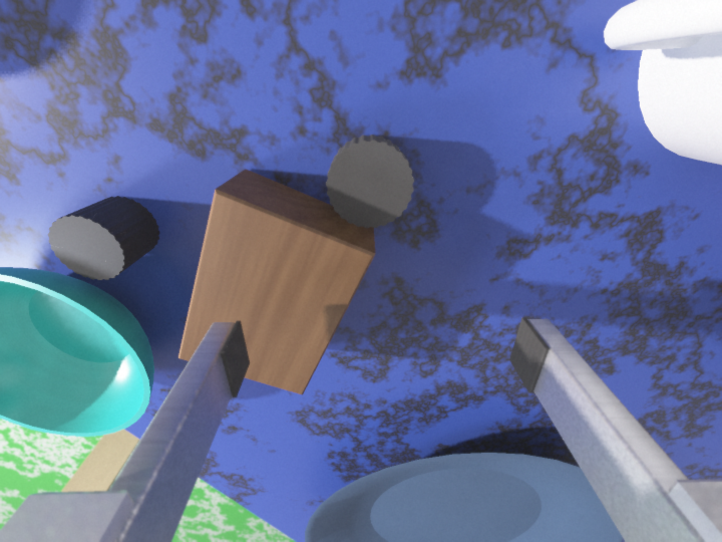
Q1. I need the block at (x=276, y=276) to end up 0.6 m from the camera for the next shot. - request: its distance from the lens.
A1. about 0.127 m

